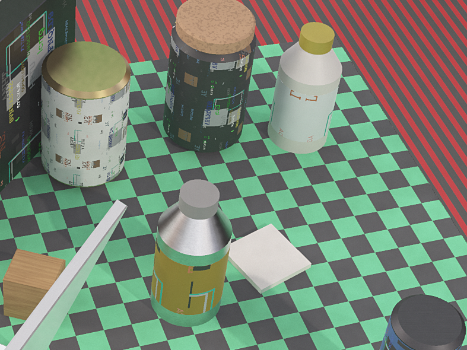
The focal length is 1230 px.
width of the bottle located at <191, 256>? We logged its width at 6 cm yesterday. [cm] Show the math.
Actual span ≈ 6.0 cm, as given
There's nothing to calculate: the width is 6.0 cm.
